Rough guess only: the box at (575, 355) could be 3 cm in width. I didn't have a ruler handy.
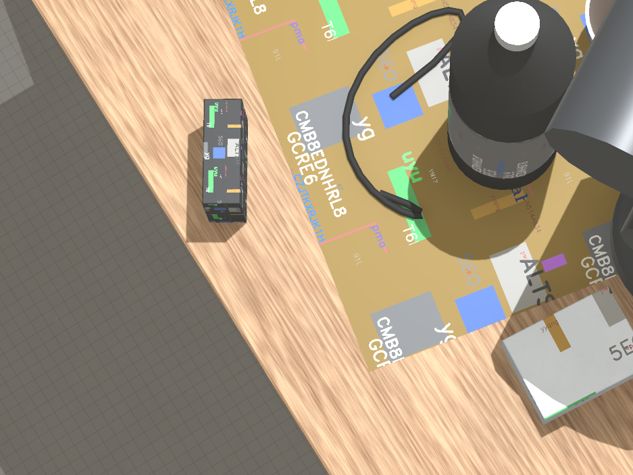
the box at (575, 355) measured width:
9 cm
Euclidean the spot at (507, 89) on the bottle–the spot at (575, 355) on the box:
28 cm
